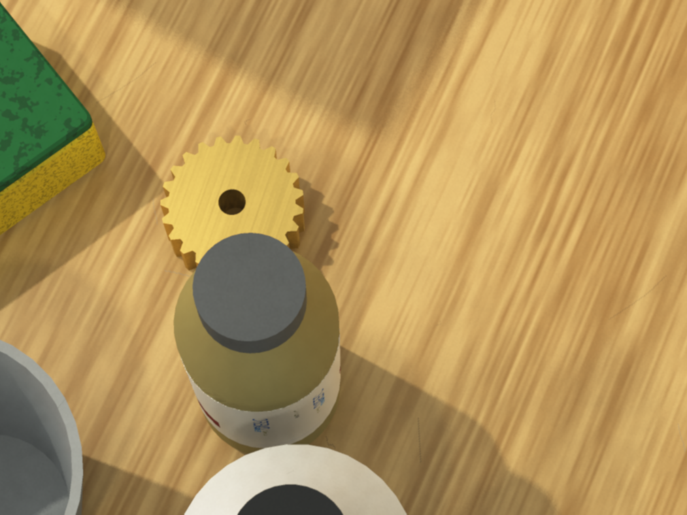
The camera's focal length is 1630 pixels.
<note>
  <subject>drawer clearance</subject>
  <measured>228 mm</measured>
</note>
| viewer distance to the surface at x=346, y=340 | 548 mm |
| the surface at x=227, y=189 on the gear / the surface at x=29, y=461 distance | 110 mm |
